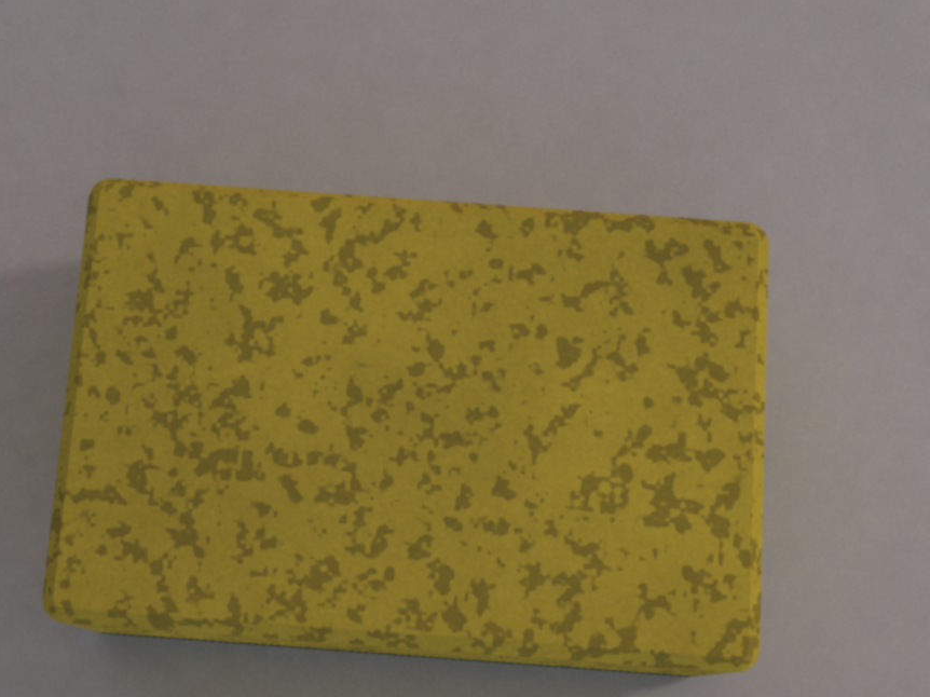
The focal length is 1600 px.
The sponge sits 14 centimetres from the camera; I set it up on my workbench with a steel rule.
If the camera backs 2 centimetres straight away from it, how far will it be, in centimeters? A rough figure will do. Going by the figure you gave, it's 16 centimetres.
